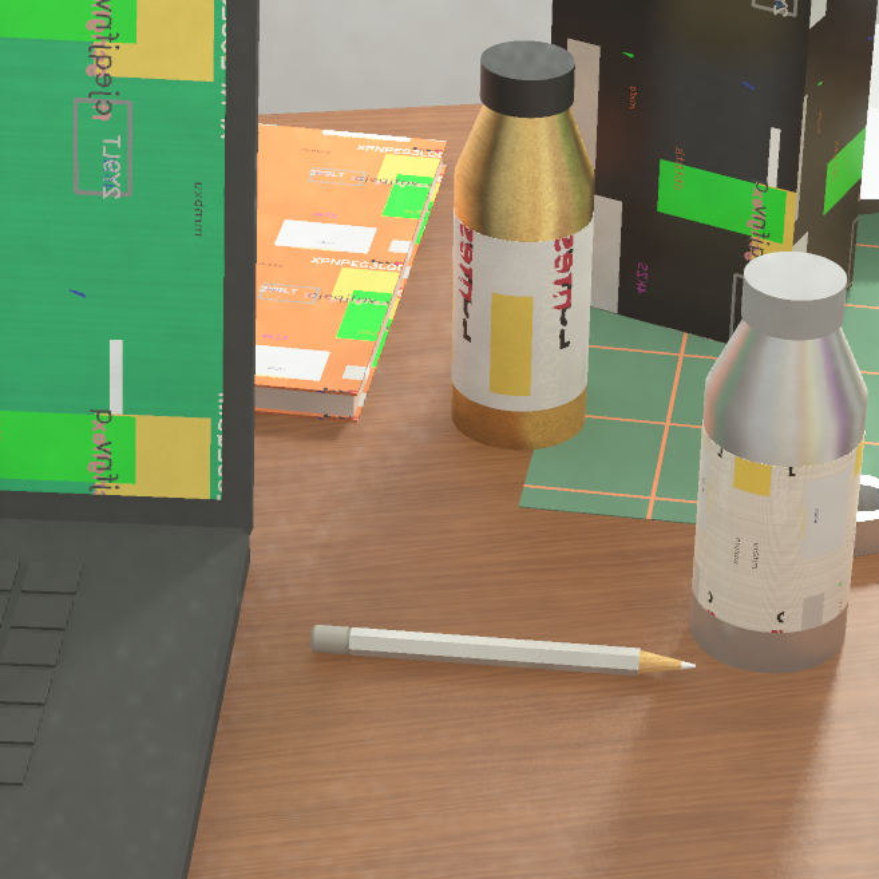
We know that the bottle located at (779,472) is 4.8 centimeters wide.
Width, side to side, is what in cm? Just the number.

4.8

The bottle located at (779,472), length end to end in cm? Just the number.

13.1

